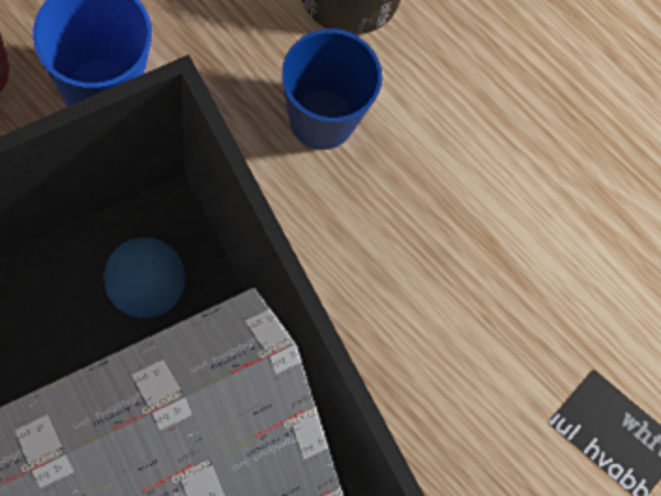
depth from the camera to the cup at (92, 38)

98.8 cm

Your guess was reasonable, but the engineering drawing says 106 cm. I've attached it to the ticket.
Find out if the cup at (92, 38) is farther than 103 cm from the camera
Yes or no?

Yes

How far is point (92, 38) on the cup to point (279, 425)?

42.6 cm

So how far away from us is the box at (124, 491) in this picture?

74.6 cm

